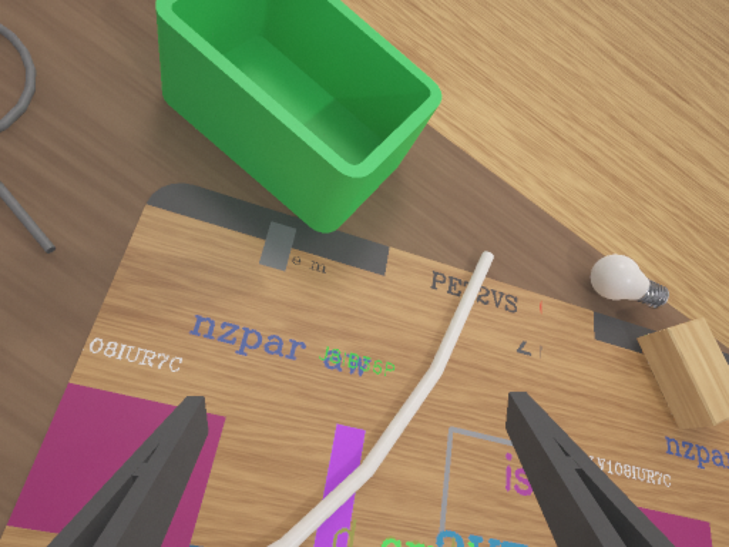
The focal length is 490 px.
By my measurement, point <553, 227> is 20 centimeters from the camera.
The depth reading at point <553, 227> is 20 centimeters.
